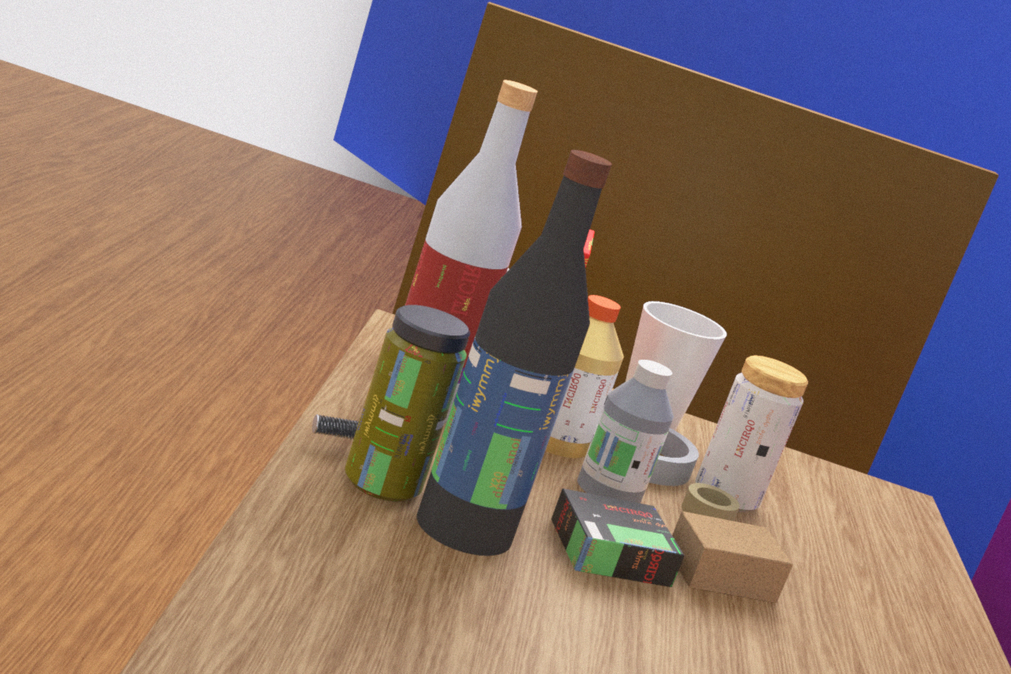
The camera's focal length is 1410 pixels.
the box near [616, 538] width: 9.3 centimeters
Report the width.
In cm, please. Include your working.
Actual size = 9.3 cm (given)
No estimate is needed, so the answer is 9.3 cm.
